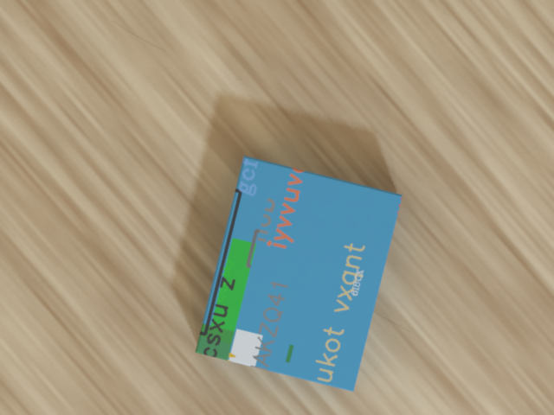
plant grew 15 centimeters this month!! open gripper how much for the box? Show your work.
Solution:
Distance from the camera ≈ 64.0 cm
Opposite edges: (220, 254), (378, 293)
Apparent size = √((378 − 220)² + (293 − 254)²) = 163 px
Focal length ≈ 1500 px
Physical size = distance from the camera × apparent size / focal length = 64.0 × 163 / 1500 = 7.0 cm
